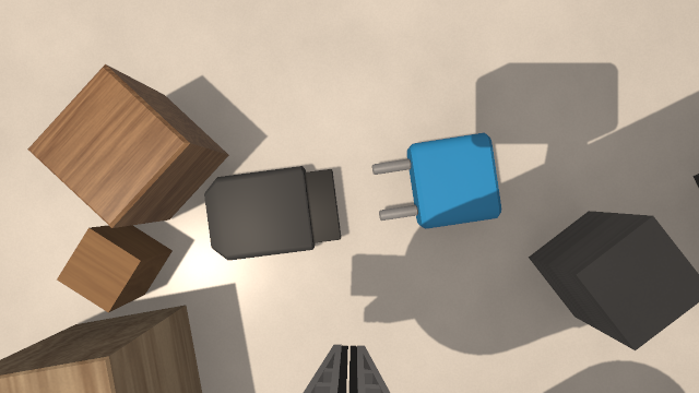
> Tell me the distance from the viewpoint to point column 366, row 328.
Close to 151 mm.
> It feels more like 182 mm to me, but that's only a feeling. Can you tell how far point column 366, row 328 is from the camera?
I'd estimate 151 mm.
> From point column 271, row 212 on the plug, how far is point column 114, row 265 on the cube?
60 mm
